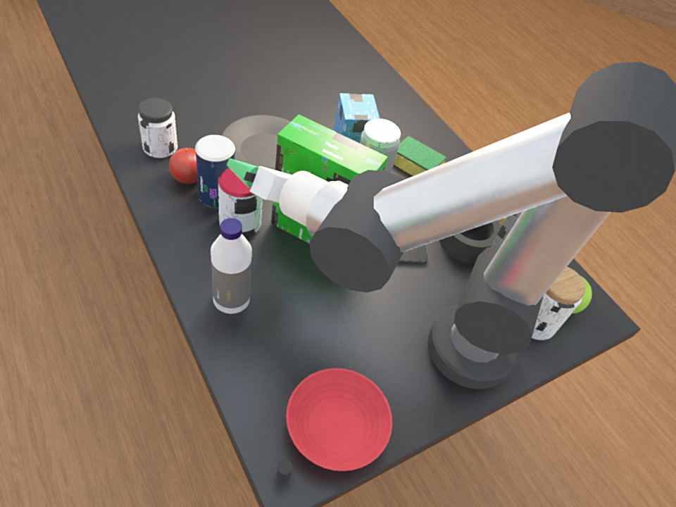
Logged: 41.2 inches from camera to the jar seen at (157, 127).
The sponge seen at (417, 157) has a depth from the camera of 45.7 inches.
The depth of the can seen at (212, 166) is 38 inches.
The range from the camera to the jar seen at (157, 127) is 41.2 inches.
